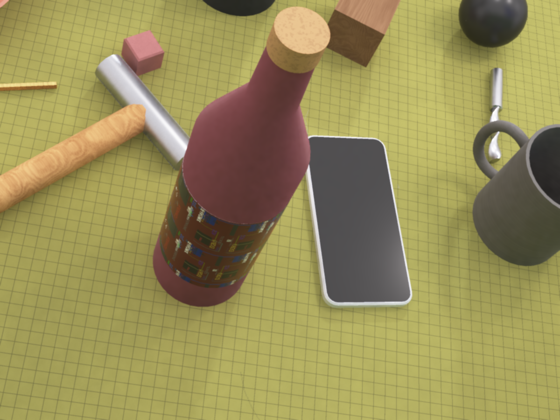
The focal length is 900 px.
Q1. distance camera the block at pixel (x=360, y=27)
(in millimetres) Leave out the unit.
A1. 816

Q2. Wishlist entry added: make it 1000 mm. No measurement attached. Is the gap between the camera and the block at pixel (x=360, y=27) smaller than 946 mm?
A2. yes

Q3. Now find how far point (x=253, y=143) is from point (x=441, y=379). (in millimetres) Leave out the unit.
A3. 310

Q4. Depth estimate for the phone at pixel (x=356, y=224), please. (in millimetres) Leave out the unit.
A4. 763

